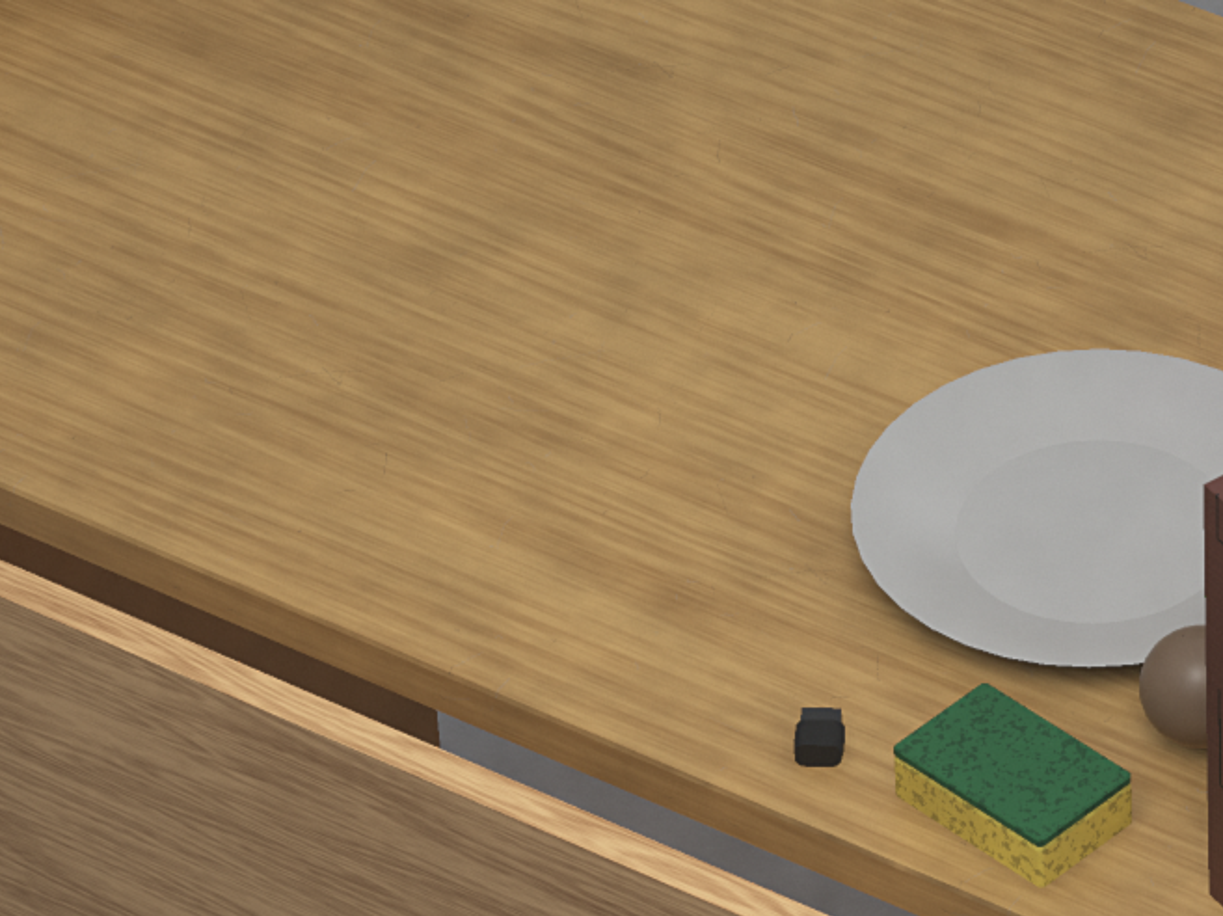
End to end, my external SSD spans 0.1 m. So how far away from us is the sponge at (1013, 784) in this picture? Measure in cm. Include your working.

True size: about 10.8 cm
Edges: (922, 726), (1104, 842)
Size in pixels = sqrt((1104 - 922)^2 + (842 - 726)^2) = 216 px
Focal length: about 8310 px
Depth = focal length * true size / size in pixels = 8310 * 10.8 / 216 = 415.5 cm
